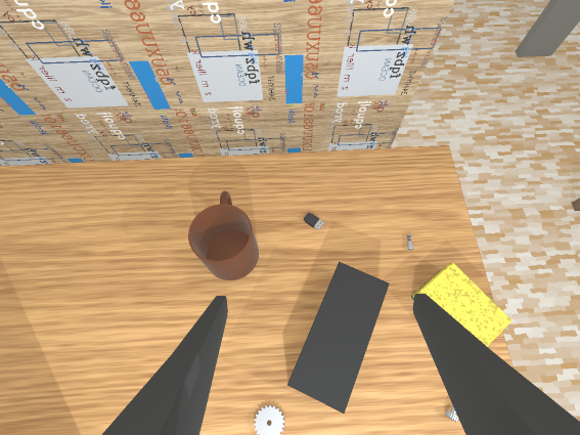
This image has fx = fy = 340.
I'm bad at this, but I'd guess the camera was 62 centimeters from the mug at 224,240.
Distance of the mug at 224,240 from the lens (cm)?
The distance from the camera to the mug at 224,240 is 50.9 centimeters.

